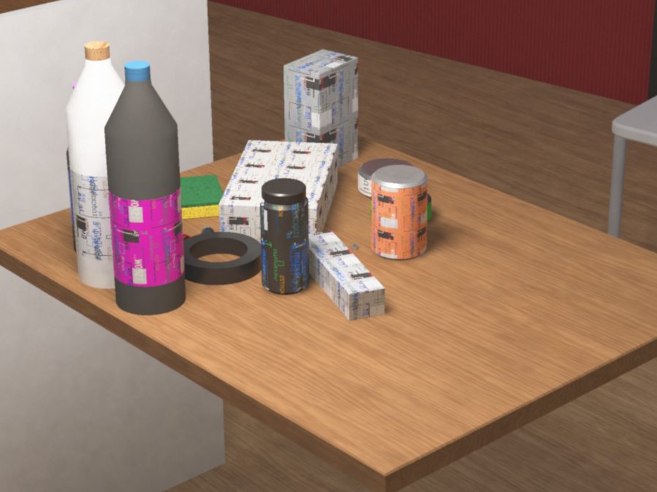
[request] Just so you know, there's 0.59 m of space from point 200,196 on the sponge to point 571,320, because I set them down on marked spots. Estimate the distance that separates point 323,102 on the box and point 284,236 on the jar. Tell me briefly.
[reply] It comes to 0.41 m.
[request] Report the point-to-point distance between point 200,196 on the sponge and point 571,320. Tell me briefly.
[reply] Straight line: 0.59 m.
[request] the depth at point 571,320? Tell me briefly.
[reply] 2.05 m.
